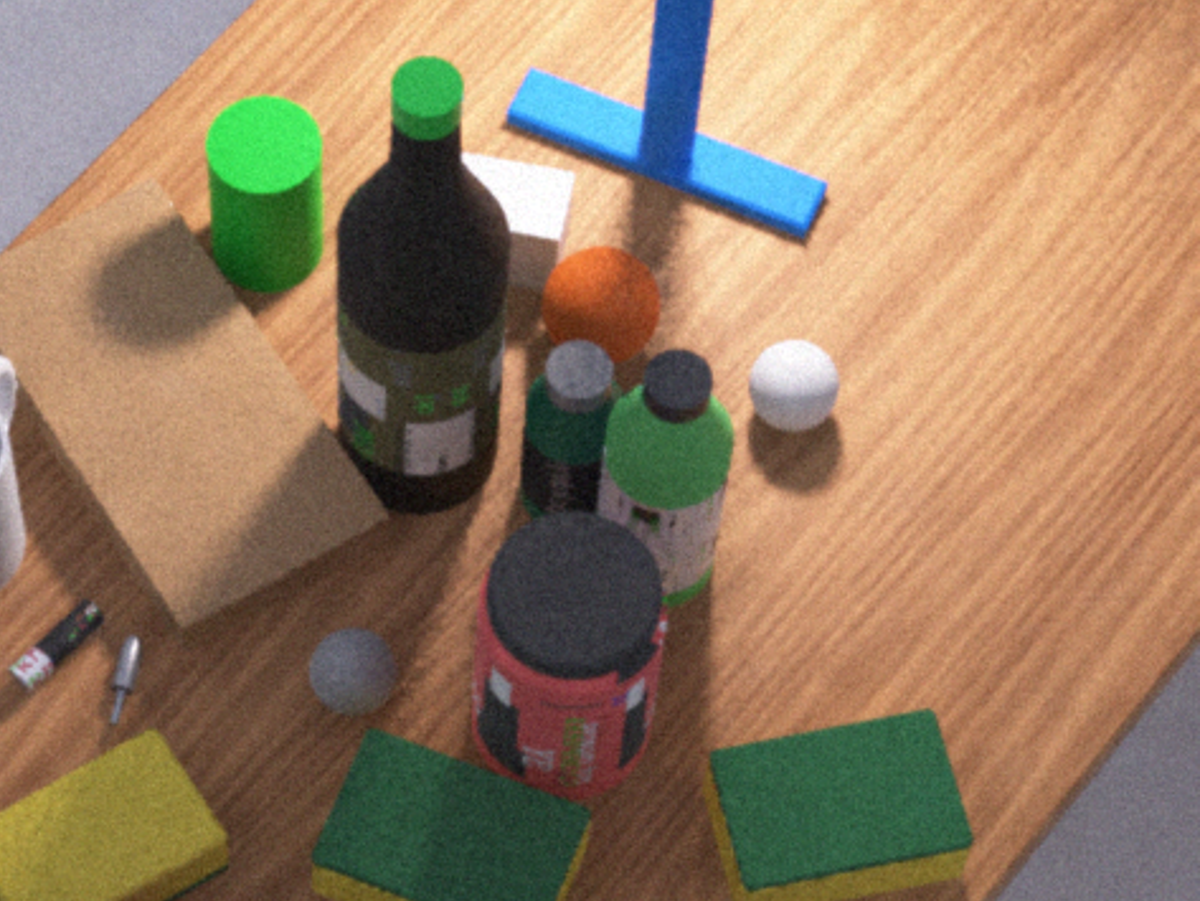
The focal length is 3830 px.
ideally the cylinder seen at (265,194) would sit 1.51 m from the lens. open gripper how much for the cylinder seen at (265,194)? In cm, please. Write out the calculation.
Depth ≈ 180.2 cm
Edge pixels: (210, 195), (321, 192)
Apparent size = √((321 − 210)² + (195 − 192)²) = 111 px
Physical size = depth × apparent size ÷ focal length = 180.2 × 111 ÷ 3830 = 5.2 cm
